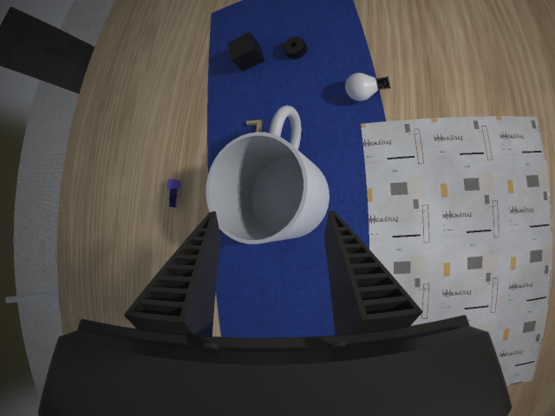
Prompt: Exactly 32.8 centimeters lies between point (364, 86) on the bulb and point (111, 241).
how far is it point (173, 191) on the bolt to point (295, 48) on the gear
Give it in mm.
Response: 175

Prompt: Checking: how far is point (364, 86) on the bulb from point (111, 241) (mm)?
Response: 328

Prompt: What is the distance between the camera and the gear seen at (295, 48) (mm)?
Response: 211

